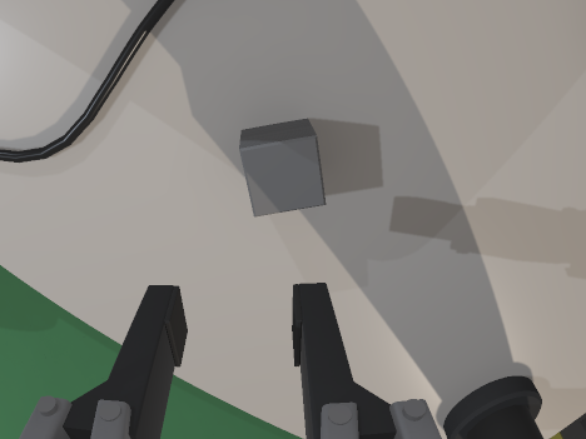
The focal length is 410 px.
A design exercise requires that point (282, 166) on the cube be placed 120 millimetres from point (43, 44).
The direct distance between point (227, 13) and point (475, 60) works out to 114 millimetres.
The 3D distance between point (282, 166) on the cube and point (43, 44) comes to 123 millimetres.
